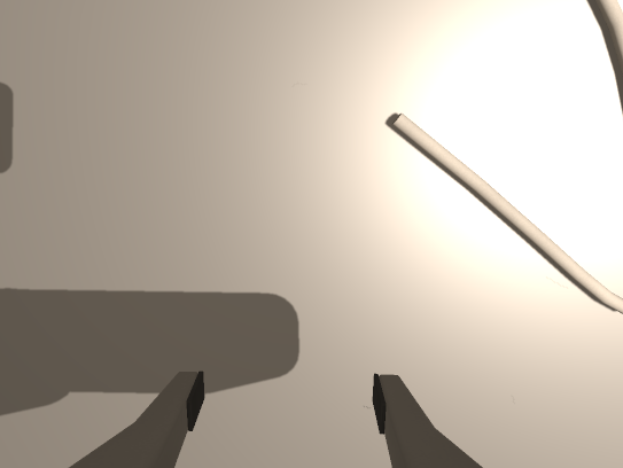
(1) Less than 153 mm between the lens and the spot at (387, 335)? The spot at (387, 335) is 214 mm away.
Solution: no
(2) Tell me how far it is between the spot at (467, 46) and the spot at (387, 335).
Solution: about 129 mm
